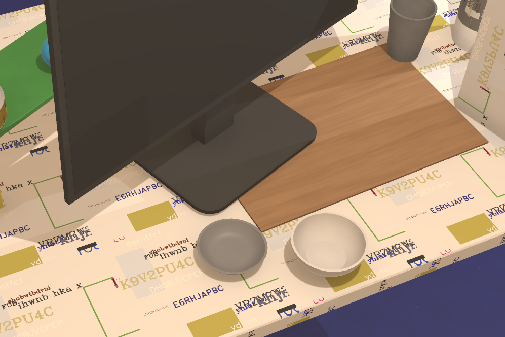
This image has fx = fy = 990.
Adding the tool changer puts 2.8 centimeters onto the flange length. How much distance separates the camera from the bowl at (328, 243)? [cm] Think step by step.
Actual span ≈ 9.0 cm
Edge pixels: (291, 244), (367, 244)
Span in pixels = 367 - 291 = 76 px
Depth = focal length * actual span / span in pixels = 990 * 9.0 / 76 = 117.2 cm
